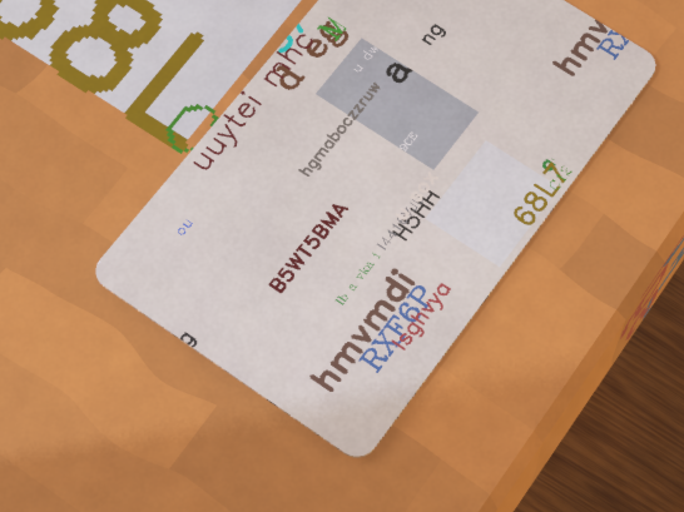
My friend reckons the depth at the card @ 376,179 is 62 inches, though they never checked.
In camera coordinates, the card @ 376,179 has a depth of 11 inches.
